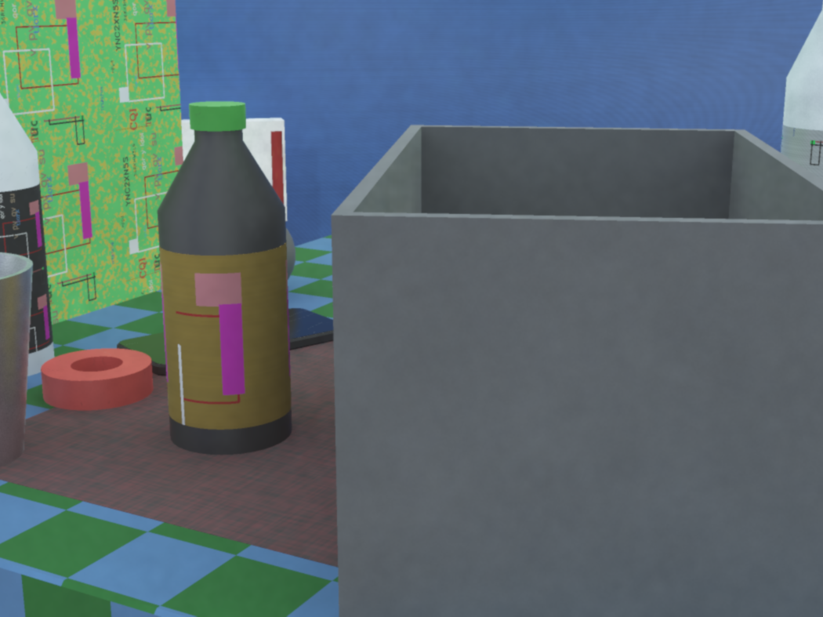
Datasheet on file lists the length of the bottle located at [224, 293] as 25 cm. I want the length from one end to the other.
It's 25 cm long.
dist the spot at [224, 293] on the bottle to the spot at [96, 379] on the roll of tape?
Straight line: 18.2 cm.
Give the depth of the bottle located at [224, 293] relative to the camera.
The camera is 81.9 cm from the bottle located at [224, 293].
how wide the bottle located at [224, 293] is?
8.8 cm wide.
